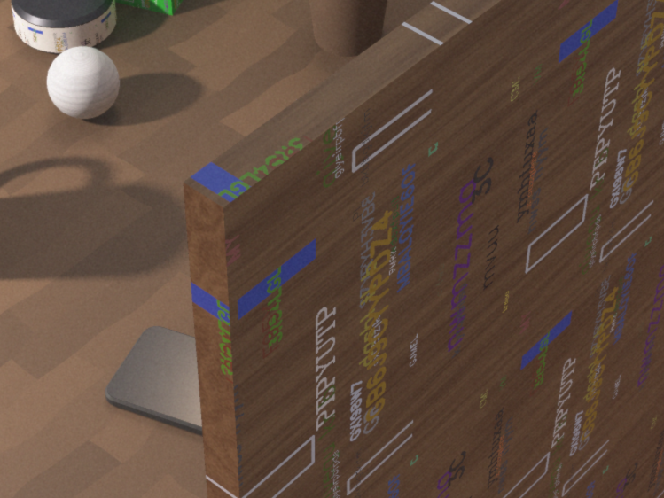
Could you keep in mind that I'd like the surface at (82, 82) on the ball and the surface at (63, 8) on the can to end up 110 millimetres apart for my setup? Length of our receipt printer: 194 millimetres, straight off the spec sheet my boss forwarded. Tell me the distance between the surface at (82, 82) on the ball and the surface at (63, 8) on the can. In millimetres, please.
113
